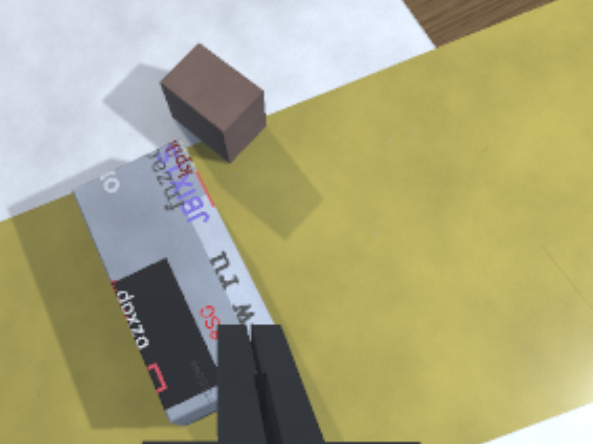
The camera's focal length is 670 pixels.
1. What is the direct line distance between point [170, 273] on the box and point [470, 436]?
A straight line from point [170, 273] on the box to point [470, 436] would be 16.5 centimeters long.
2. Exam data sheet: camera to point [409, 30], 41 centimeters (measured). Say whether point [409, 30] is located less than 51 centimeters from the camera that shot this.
Yes
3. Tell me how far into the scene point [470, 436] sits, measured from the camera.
Point [470, 436] is at a depth of 33.6 centimeters.
